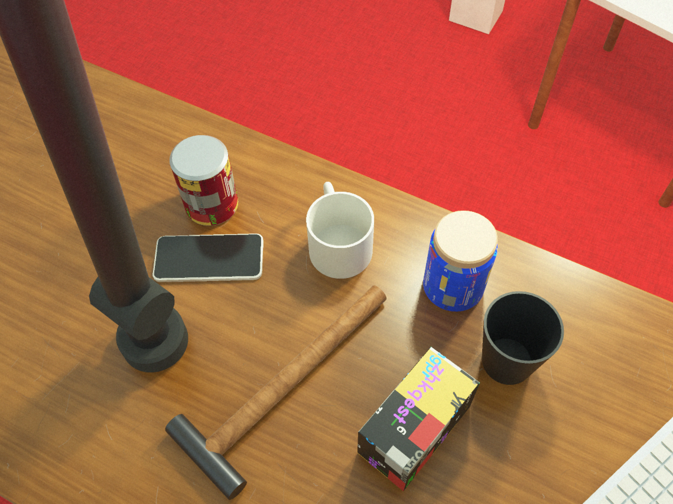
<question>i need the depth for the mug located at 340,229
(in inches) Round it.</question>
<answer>39 in</answer>
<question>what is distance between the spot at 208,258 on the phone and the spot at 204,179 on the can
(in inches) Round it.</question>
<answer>4 in</answer>
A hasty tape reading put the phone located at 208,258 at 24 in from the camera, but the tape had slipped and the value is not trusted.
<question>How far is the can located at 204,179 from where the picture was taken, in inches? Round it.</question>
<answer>36 in</answer>
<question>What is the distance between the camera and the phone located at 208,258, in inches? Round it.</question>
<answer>38 in</answer>
